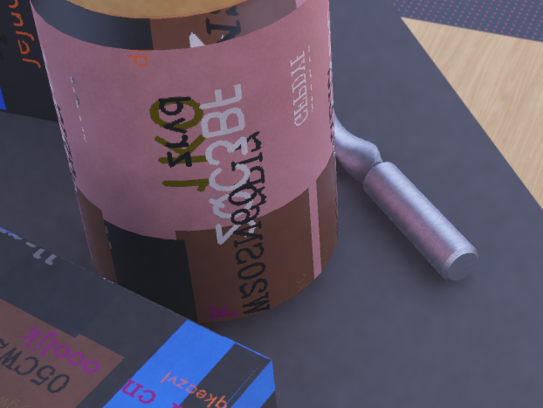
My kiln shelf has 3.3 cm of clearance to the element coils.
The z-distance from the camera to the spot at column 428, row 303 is 30.9 cm.
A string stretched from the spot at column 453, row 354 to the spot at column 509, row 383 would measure 1.7 cm.
